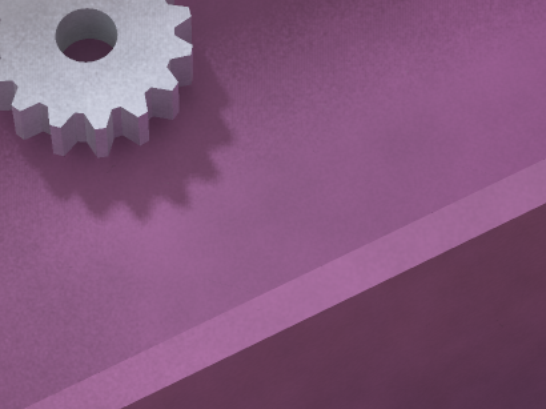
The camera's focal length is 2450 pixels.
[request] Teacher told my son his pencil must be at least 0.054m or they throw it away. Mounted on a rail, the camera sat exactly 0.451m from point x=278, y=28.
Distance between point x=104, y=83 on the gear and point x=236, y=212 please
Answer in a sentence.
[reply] Measured point to point, point x=104, y=83 on the gear and point x=236, y=212 are 0.033m apart.
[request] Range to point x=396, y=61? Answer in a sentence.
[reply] The distance between the lens and point x=396, y=61 is 0.448m.
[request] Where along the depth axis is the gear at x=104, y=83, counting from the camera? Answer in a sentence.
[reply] The distance between the lens and the gear at x=104, y=83 is 0.433m.
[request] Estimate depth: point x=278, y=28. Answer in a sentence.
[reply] The distance from the camera to point x=278, y=28 is 0.451m.
